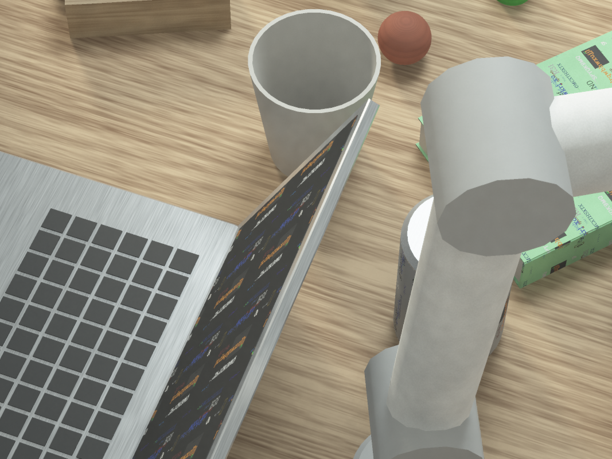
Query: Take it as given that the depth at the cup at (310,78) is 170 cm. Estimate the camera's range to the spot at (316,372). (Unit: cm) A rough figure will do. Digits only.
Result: 158
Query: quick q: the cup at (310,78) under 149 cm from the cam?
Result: nope
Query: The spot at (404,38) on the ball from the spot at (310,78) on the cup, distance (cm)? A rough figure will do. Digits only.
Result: 11
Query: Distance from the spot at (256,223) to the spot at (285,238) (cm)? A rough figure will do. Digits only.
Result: 15
